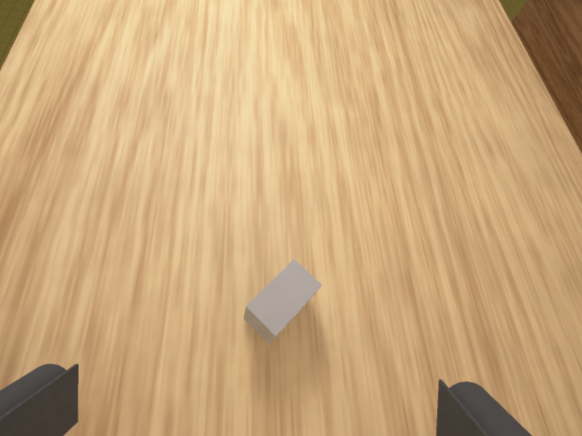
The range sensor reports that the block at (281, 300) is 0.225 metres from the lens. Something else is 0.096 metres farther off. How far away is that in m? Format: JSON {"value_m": 0.321}
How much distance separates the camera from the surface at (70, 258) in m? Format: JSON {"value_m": 0.255}
